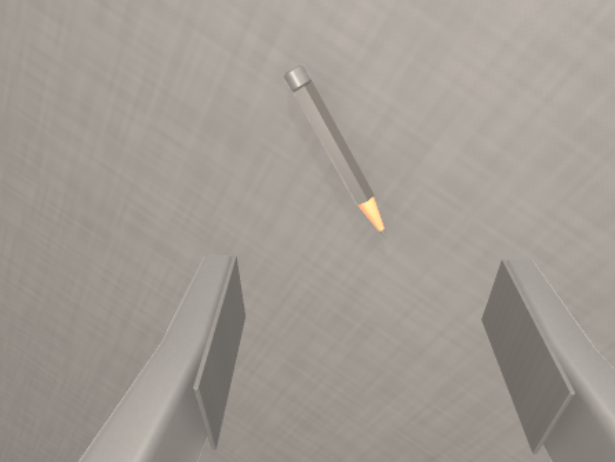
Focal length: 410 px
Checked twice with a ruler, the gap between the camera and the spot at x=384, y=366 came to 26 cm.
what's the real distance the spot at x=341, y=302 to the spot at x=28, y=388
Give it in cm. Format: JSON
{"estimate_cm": 32.4}

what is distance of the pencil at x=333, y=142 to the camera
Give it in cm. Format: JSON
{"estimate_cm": 19.3}

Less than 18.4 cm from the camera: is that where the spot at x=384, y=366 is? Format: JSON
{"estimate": false}

